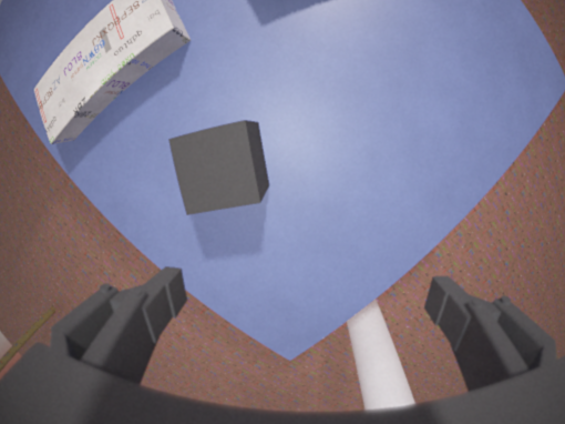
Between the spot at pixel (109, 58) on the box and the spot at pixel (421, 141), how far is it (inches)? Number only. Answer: 11.4
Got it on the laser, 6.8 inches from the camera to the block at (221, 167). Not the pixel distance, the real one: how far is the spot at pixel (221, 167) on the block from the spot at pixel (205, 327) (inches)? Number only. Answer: 56.2
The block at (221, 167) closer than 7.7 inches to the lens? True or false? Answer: True.
